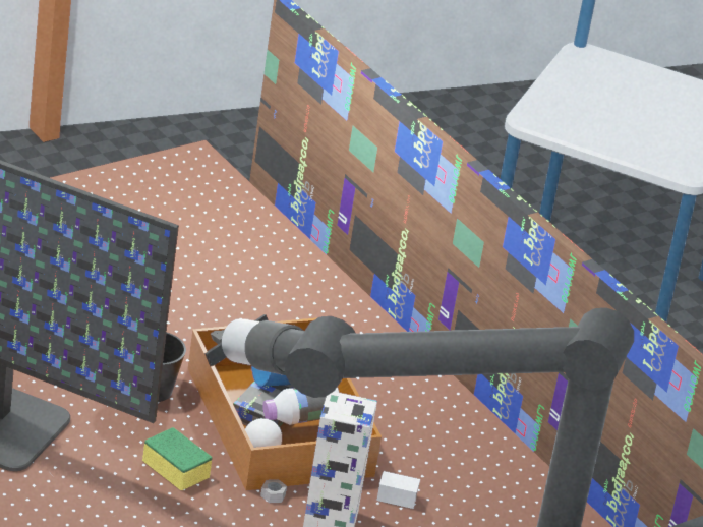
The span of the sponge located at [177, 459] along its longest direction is 0.1 meters.
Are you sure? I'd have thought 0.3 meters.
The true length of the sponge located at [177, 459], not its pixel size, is 0.1 meters.
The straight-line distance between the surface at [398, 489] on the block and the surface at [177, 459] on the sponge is 0.3 meters.
